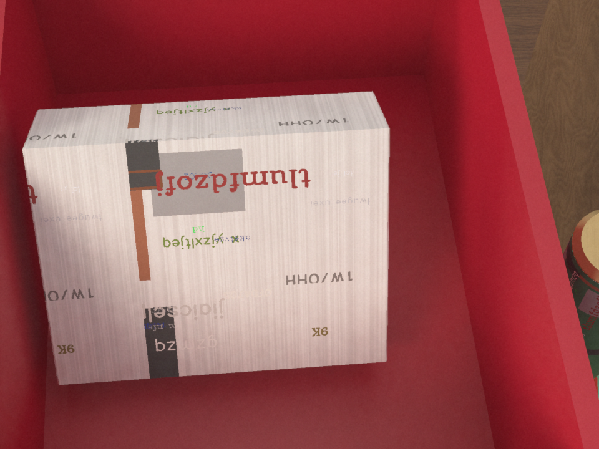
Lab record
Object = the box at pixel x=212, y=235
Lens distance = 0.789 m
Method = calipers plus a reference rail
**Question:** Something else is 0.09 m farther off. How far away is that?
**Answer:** 0.879 m

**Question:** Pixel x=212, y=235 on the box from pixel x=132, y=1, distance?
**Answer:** 0.263 m

